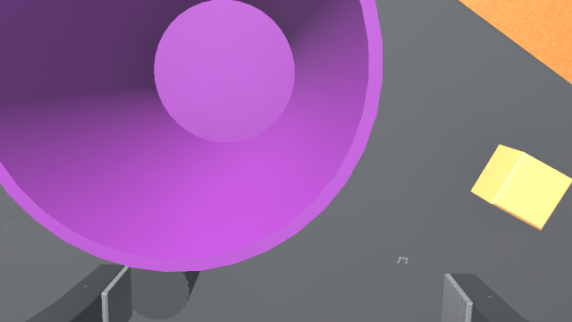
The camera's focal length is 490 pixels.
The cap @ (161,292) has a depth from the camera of 7.7 inches.
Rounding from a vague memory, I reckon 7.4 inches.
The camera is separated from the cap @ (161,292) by 7.7 inches.
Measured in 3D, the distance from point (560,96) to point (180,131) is 6.4 inches.
